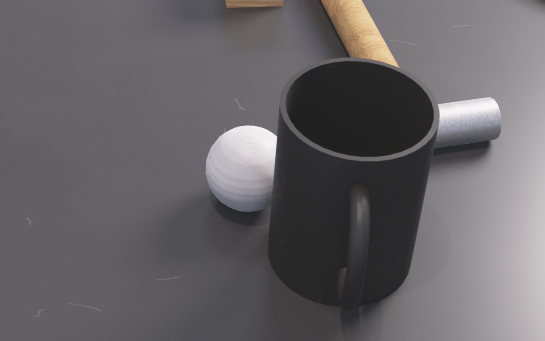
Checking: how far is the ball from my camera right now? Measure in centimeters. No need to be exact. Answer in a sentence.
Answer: It's roughly 68cm from the lens.
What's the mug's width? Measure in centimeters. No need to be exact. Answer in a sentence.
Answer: It's about 8cm across.
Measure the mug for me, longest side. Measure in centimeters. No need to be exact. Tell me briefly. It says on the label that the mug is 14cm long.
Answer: 14cm.
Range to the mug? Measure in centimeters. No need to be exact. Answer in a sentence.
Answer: That's 63cm.
